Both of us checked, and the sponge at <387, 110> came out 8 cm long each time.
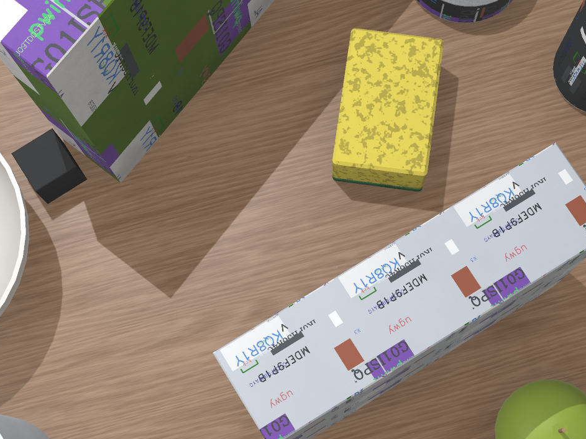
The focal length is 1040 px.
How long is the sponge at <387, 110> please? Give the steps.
Real size = 8.0 cm (your figure)
There's nothing to calculate: the length is 8.0 cm.
